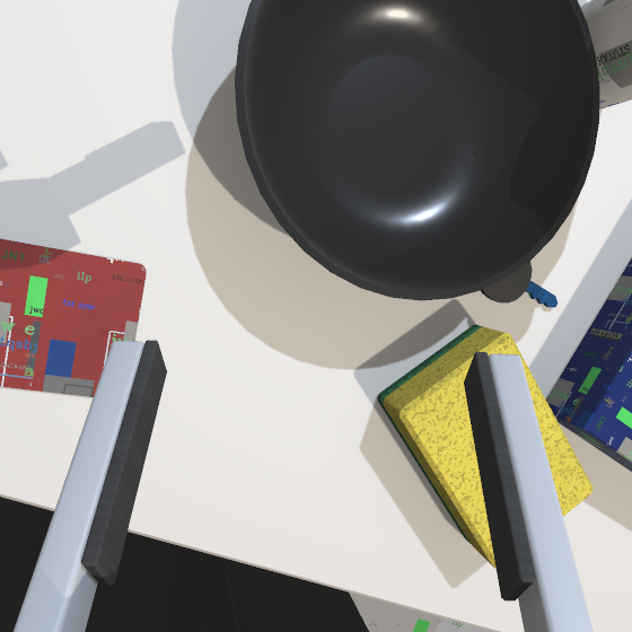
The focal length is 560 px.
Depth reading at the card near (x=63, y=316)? around 21.2 cm
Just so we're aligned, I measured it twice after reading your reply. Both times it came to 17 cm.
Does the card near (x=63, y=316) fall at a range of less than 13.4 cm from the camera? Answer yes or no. no
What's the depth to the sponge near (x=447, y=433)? around 18.4 cm
